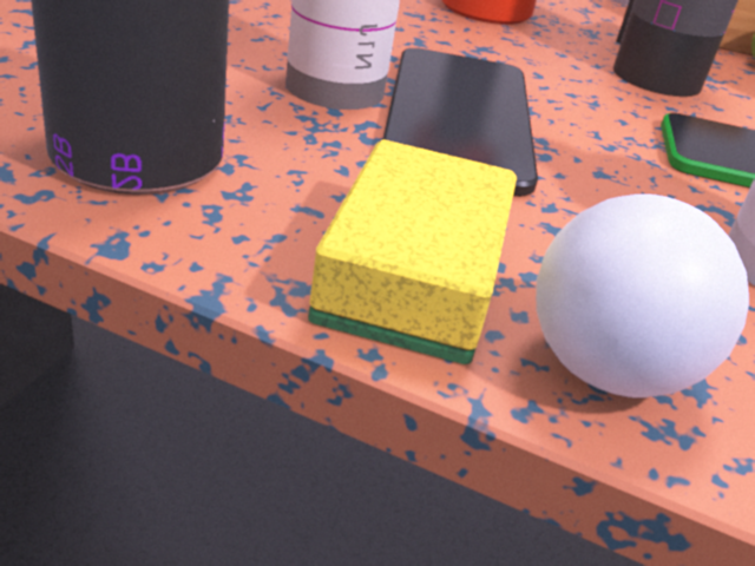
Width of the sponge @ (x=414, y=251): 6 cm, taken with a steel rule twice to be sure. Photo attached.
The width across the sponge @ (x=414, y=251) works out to 6 cm.
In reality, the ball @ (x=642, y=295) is 7 cm wide.
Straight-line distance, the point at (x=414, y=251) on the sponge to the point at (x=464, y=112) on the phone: 19 cm.
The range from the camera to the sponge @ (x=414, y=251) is 28 cm.
